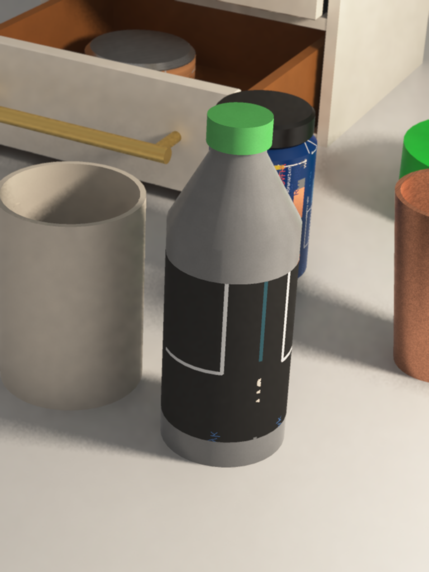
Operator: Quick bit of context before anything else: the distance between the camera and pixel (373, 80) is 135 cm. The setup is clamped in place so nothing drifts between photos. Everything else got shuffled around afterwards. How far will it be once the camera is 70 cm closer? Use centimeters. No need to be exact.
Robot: 65 cm
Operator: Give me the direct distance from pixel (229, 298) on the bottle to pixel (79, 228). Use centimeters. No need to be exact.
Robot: 11 cm
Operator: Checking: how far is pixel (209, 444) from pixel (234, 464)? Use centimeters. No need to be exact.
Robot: 2 cm
